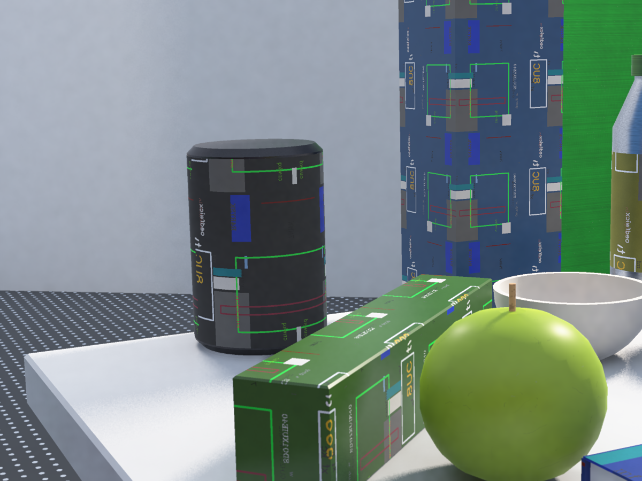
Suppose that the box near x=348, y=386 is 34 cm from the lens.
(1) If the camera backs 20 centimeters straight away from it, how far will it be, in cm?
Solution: 54 centimeters.
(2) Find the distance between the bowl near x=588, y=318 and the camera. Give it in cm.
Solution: Approximately 46.3 centimeters.
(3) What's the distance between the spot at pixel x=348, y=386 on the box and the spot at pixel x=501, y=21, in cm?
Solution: Approximately 25.2 centimeters.
